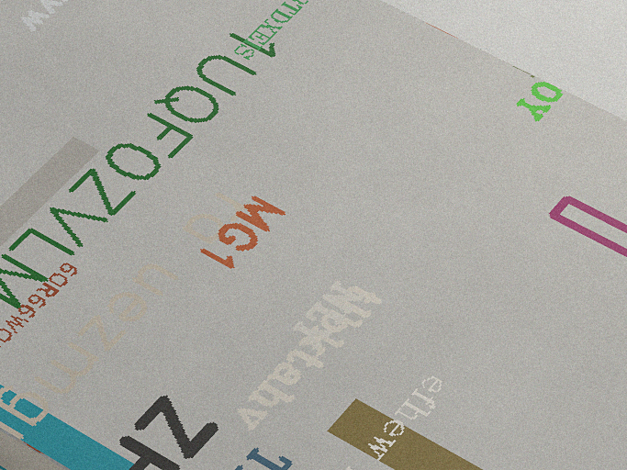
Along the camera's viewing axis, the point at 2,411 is 479 mm out.
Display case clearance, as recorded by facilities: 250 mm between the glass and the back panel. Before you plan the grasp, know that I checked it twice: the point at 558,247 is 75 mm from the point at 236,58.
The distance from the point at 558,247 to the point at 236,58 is 75 mm.
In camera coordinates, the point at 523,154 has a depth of 517 mm.
